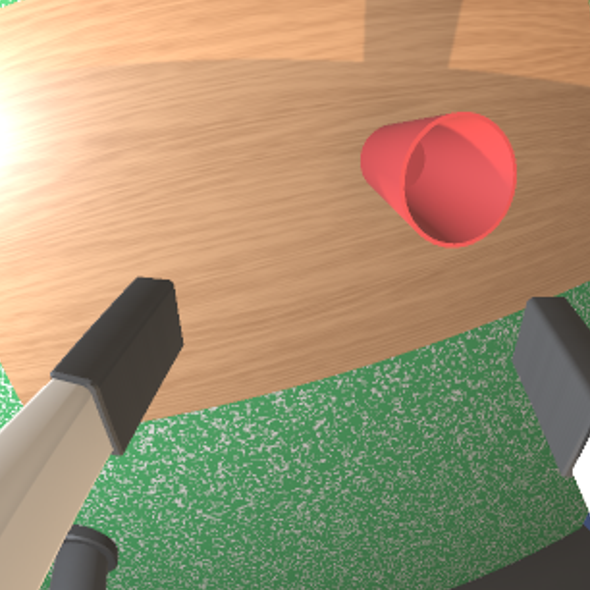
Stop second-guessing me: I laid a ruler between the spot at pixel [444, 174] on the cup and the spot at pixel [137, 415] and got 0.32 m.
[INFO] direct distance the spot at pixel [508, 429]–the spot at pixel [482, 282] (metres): 0.24
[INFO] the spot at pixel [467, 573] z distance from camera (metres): 0.695
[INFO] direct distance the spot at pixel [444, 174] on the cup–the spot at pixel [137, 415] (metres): 0.32
